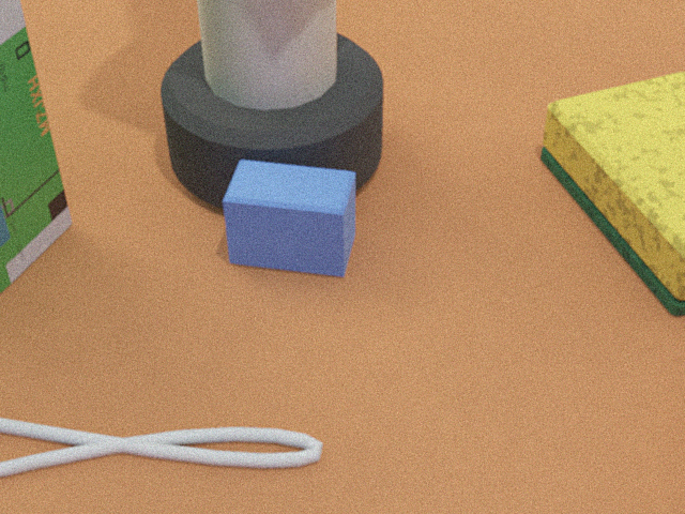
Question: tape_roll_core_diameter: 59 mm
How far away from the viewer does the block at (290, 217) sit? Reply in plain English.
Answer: 321 mm.

